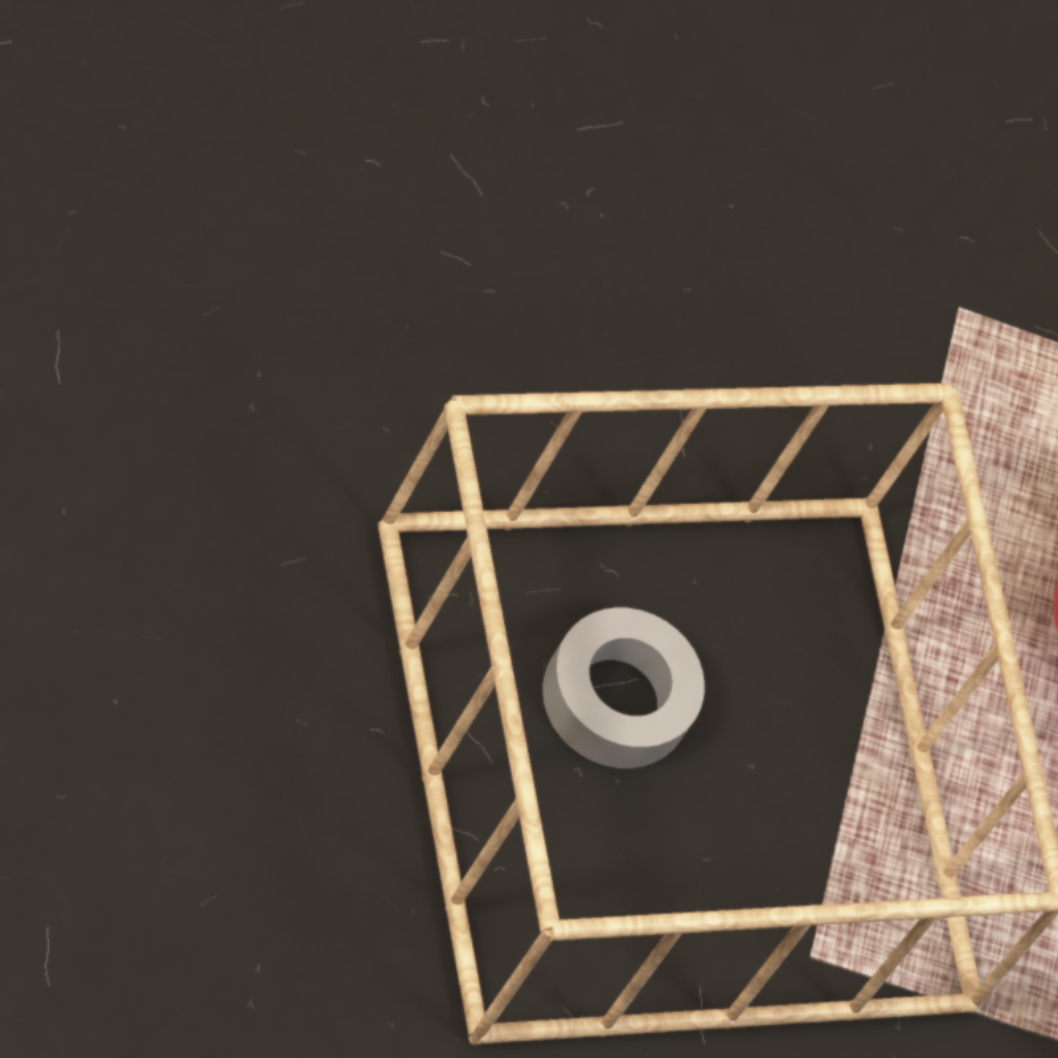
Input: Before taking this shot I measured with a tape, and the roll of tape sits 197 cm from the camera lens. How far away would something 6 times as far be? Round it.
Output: 1182 cm
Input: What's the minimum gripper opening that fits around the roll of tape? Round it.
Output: 5 cm
